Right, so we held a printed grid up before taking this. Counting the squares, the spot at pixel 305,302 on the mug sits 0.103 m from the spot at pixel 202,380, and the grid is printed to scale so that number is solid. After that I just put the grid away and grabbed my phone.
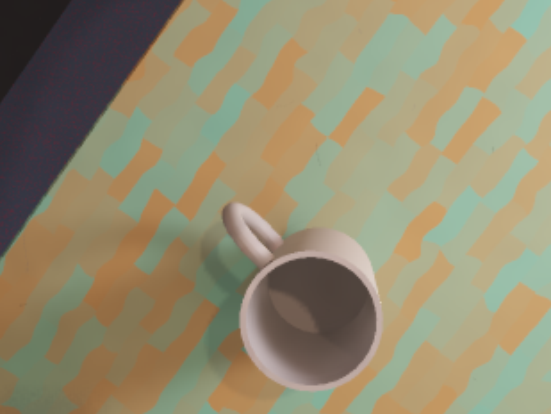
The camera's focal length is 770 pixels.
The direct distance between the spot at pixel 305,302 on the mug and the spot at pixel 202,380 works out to 0.103 m.
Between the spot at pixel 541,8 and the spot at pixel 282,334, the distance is 0.306 m.
